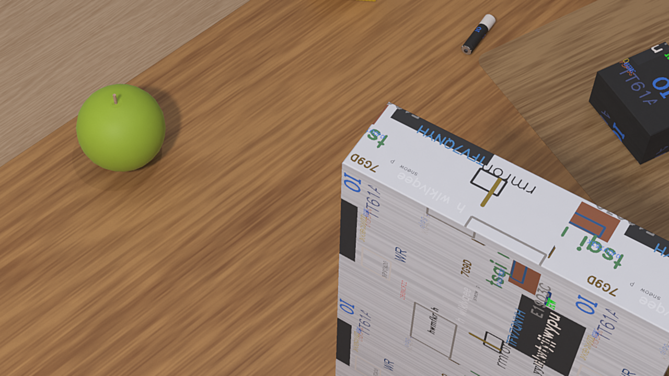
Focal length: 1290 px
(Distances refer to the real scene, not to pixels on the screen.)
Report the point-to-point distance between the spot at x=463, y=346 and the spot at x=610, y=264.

Close to 147 millimeters.

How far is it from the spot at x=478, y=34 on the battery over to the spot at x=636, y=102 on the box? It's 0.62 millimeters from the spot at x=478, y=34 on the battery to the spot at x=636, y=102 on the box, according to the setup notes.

I think there's been a mix-up: it looks like 158 millimeters, not 0.62 millimeters.

